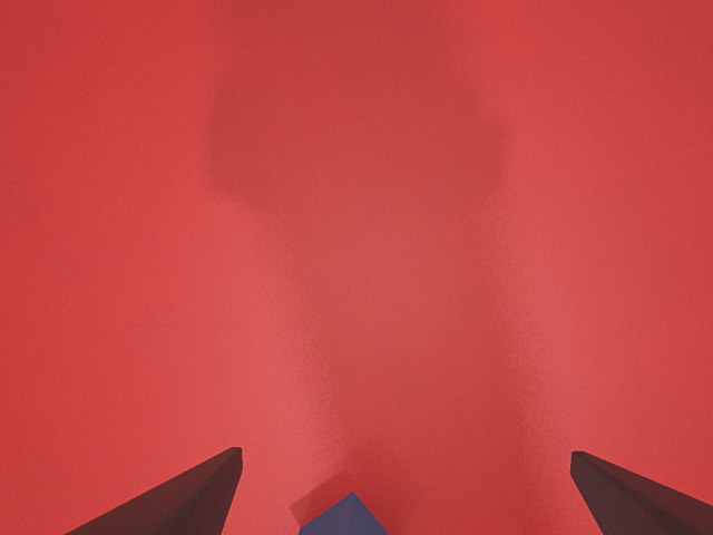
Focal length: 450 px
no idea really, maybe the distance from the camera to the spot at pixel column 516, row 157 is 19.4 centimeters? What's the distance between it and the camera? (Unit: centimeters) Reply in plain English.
The camera is separated from the spot at pixel column 516, row 157 by 21.9 centimeters.

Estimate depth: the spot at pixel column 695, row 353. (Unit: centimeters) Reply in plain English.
The camera is separated from the spot at pixel column 695, row 353 by 22.7 centimeters.

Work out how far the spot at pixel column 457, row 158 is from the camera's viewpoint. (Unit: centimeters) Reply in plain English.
The spot at pixel column 457, row 158 sits 22.1 centimeters from the camera.

